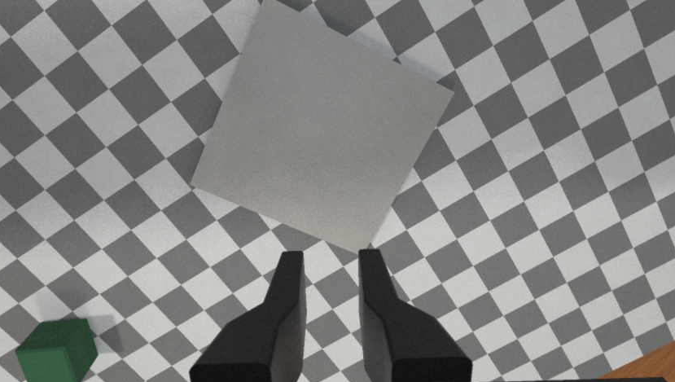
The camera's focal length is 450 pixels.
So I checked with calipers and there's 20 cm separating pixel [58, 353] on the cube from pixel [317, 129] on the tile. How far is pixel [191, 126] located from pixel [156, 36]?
It comes to 4.9 cm.
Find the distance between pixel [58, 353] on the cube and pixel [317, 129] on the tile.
20 cm
